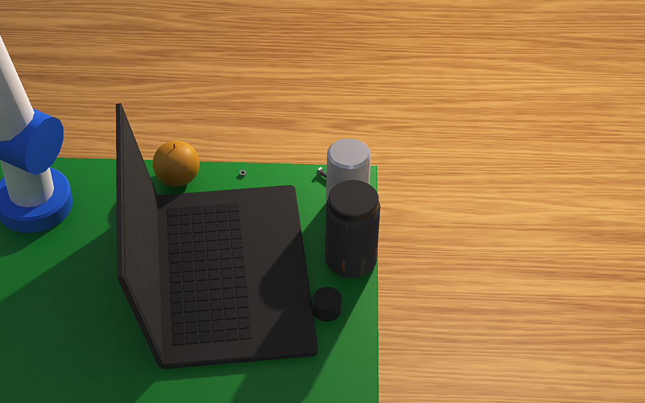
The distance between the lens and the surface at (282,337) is 1.77 metres.
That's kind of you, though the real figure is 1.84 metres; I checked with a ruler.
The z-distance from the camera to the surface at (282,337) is 1.84 metres.
